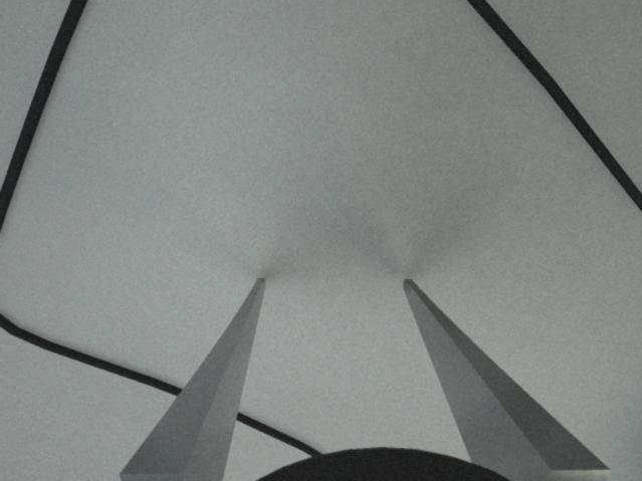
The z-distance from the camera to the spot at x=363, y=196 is 0.146 m.
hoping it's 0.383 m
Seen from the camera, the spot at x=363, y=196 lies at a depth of 0.146 m.
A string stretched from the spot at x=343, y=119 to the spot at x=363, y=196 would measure 0.032 m.
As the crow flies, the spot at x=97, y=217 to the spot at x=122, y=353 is 0.071 m.
